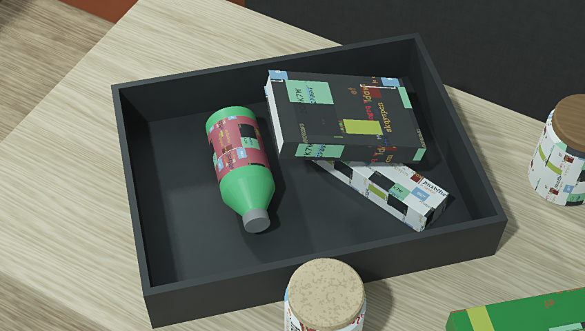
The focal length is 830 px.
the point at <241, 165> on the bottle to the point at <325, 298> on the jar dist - 0.22 m.
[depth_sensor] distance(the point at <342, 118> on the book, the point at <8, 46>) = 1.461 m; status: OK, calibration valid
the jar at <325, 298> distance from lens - 0.851 m.
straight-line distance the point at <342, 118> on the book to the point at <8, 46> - 1.461 m.
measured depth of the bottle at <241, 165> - 1.012 m.
